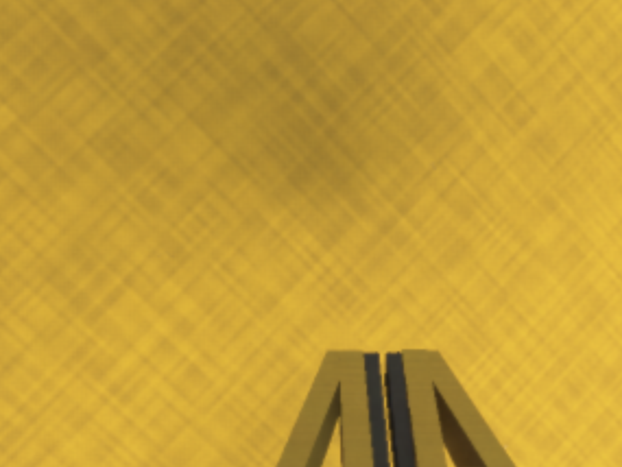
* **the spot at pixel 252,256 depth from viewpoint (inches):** 6
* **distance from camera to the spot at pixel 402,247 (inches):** 6.3
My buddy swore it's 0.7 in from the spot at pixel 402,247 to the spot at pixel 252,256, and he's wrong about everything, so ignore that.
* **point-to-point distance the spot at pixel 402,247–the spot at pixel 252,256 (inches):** 1
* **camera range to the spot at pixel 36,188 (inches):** 5.6
